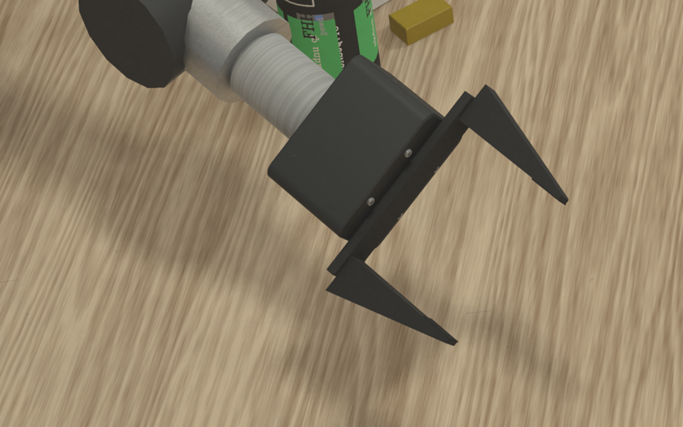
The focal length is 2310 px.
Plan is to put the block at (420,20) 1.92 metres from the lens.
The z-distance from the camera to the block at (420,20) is 1.68 metres.
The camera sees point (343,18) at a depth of 1.59 metres.
